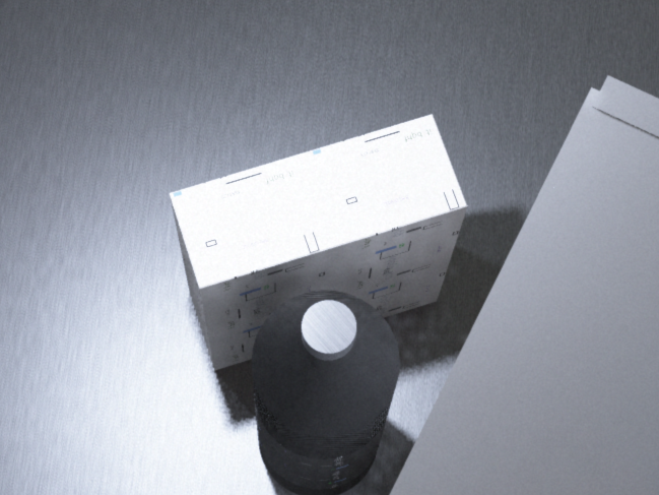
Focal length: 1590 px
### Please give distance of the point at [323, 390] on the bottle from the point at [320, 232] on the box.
124 mm

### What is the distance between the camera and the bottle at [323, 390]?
It's 900 mm away.

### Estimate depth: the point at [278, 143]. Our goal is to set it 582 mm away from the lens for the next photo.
1233 mm or so.

